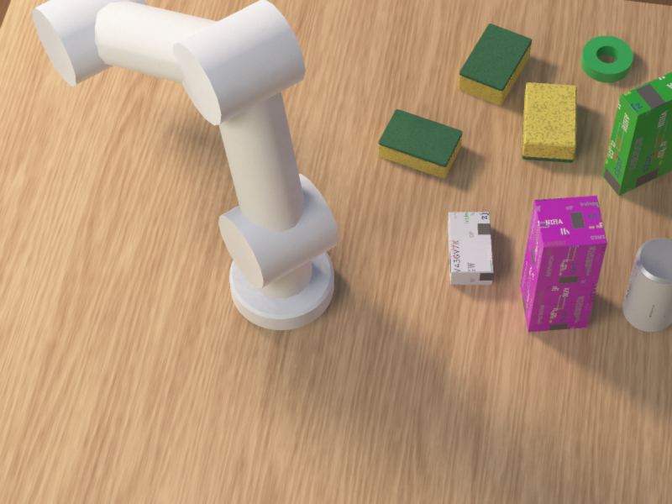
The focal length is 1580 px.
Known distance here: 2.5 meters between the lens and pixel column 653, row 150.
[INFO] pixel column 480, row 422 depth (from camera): 2.34 meters.
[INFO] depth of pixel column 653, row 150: 2.5 meters.
